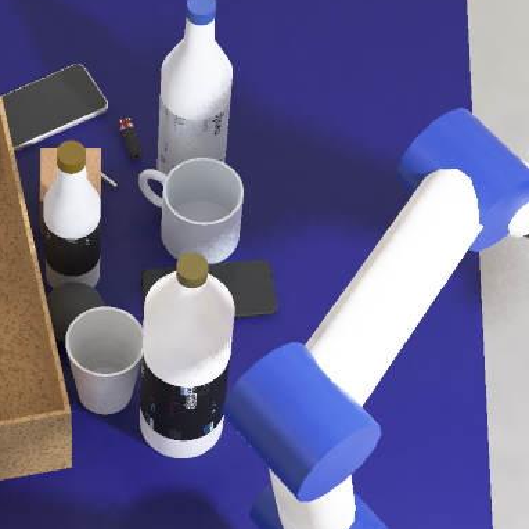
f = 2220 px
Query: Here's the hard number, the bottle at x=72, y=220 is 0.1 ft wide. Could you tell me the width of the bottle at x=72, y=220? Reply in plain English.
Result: 0.1 ft wide.
